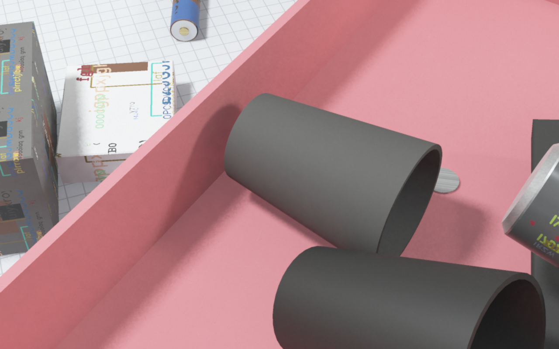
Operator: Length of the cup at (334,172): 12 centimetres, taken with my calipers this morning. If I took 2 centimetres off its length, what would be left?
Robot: 10 centimetres
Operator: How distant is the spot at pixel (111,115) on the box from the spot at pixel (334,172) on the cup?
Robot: 17 centimetres
